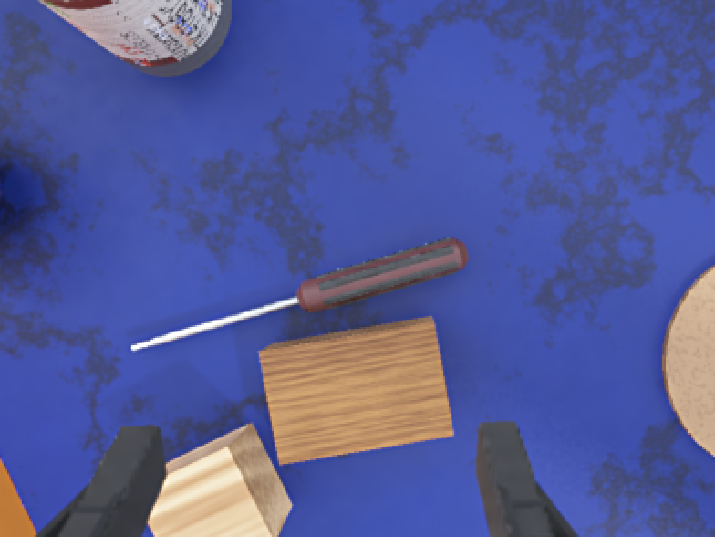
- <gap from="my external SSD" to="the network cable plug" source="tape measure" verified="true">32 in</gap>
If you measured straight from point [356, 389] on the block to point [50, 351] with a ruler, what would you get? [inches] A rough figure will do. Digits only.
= 5
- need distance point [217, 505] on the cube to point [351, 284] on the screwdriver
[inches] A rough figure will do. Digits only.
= 4
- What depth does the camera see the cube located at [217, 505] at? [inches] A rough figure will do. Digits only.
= 10
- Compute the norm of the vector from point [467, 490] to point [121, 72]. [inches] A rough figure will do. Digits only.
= 9
